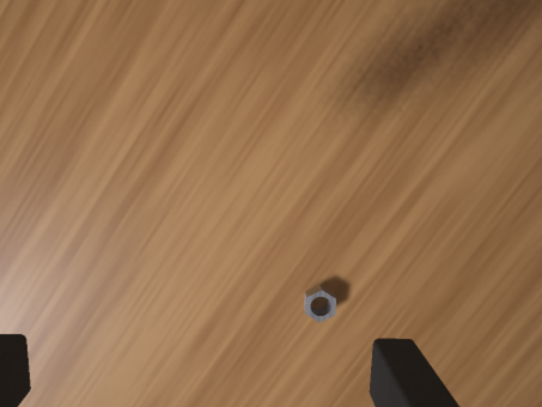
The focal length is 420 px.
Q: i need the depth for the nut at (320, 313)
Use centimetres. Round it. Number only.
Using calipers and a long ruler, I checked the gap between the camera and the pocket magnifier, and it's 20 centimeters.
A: 19
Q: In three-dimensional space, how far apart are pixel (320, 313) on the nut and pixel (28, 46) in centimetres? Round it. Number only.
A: 17
